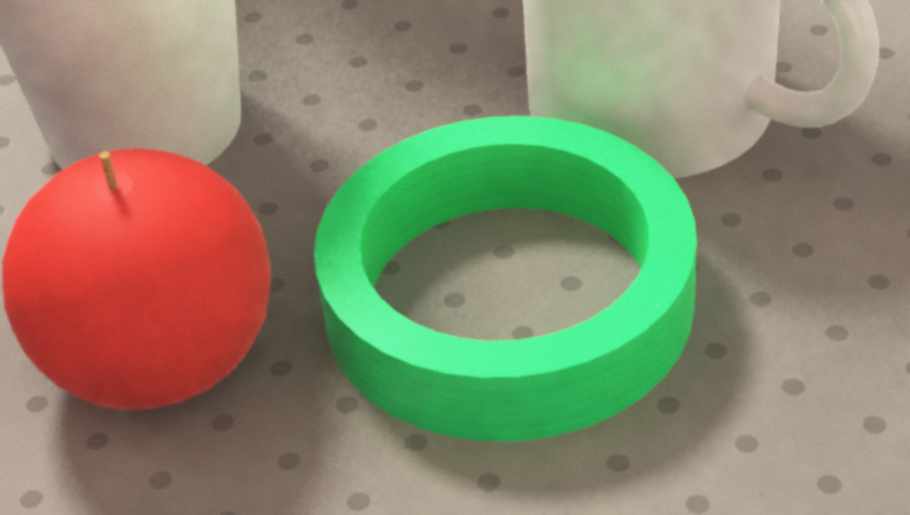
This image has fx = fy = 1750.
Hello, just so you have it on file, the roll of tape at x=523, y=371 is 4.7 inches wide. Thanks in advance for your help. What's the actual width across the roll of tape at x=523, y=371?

4.7 inches

